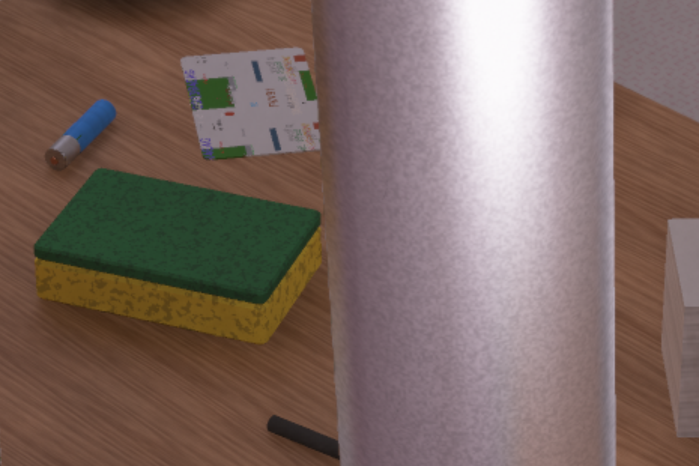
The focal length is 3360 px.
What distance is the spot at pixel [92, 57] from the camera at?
~1.466 metres
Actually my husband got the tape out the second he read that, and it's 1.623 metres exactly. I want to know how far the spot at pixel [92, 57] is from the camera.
1.623 metres
